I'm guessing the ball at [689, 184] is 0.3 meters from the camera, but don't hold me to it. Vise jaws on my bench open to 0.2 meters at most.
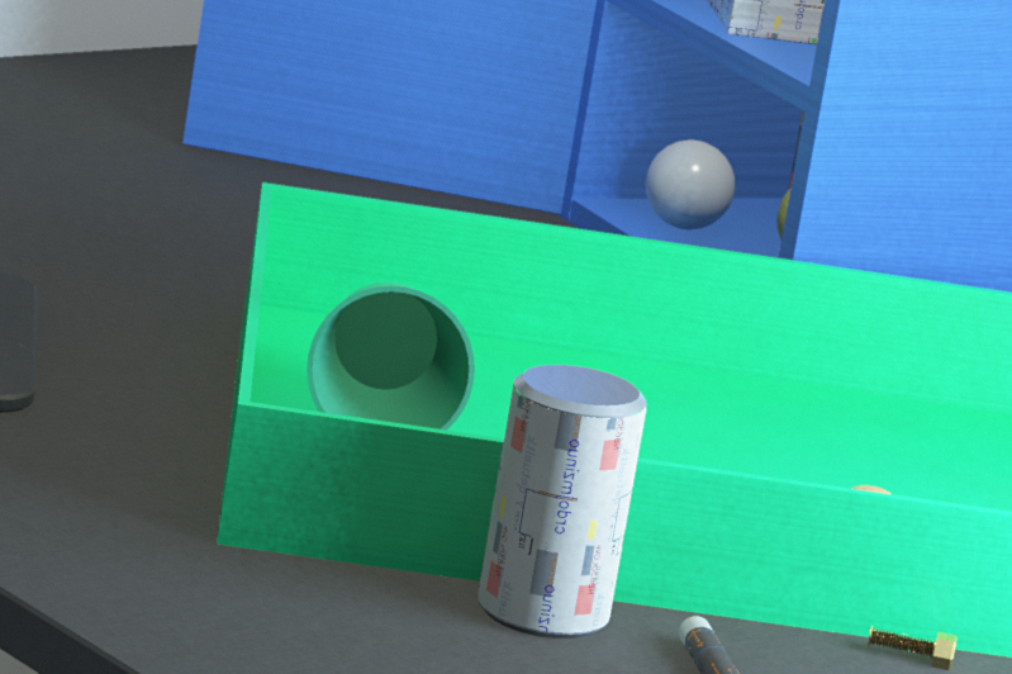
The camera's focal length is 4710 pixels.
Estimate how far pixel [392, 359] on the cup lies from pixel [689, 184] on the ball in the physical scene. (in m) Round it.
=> 0.4
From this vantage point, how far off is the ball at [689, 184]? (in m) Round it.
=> 3
